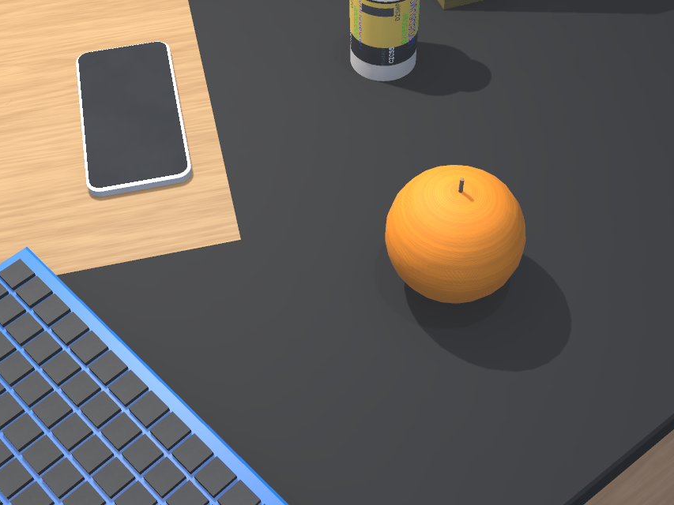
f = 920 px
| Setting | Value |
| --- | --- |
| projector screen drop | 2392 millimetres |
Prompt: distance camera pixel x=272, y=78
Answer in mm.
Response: Around 700 millimetres.

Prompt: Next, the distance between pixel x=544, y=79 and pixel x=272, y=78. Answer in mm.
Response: Around 207 millimetres.

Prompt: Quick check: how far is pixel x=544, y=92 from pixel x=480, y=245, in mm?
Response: Around 220 millimetres.

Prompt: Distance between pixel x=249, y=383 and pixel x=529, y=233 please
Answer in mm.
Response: Around 210 millimetres.

